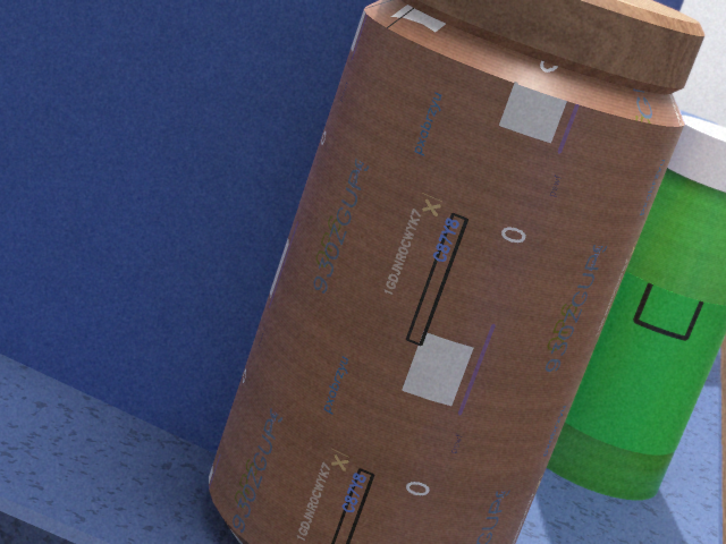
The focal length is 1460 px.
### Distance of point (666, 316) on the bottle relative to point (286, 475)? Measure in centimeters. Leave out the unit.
14.3

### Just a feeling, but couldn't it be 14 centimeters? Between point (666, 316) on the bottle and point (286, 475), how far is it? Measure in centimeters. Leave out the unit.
14.3

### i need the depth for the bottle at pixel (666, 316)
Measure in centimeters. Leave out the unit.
39.9

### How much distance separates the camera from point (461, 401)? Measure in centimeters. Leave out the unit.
28.9

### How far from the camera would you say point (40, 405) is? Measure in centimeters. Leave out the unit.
35.1

